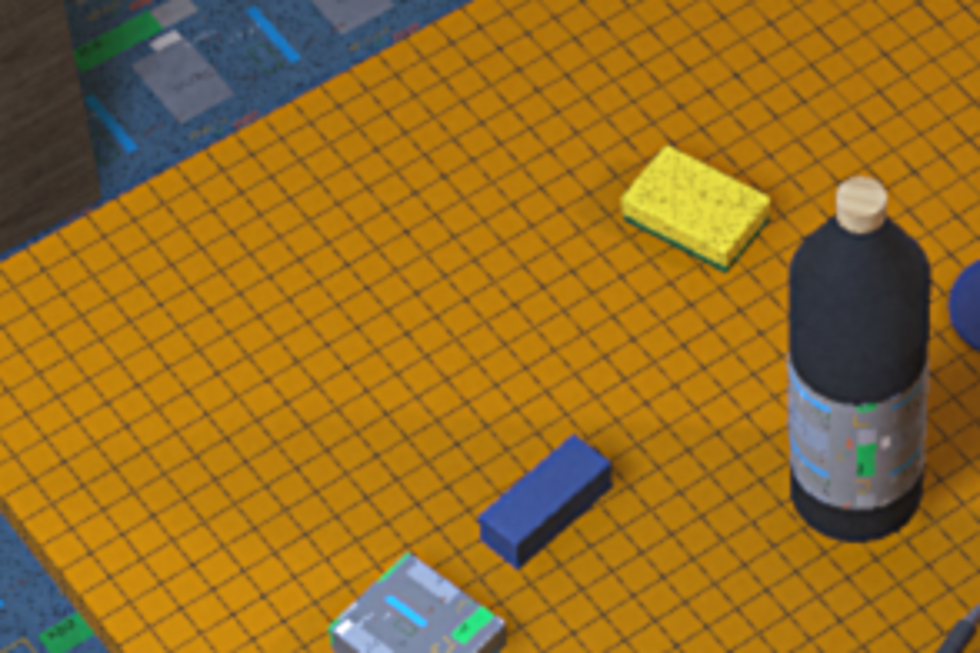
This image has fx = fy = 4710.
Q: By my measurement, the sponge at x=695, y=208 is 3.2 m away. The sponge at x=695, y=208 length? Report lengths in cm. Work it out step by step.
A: Distance from the camera ≈ 320.0 cm (your figure)
Opposite edges: (639, 180), (755, 238)
Span in pixels = √((755 - 639)² + (238 - 180)²) = 130 px
Real span = distance from the camera · span in pixels / focal length = 320.0 · 130 / 4710 = 8.8 cm
